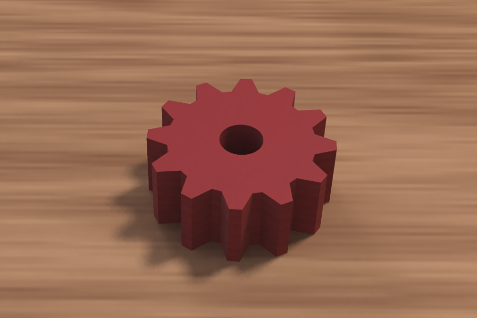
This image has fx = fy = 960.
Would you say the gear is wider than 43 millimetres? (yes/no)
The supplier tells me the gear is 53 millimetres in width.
Yes
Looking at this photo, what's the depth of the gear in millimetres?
259 millimetres
